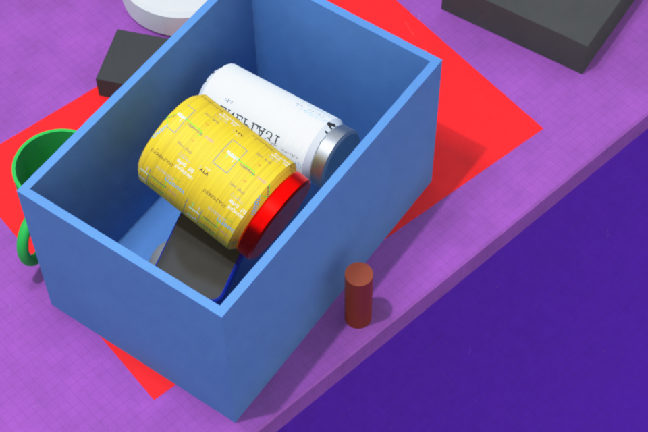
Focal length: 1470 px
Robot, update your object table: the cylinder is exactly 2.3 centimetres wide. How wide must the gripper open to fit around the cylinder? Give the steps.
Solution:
Real size ≈ 2.3 cm (your figure)
There's nothing to calculate: the width is 2.3 cm.
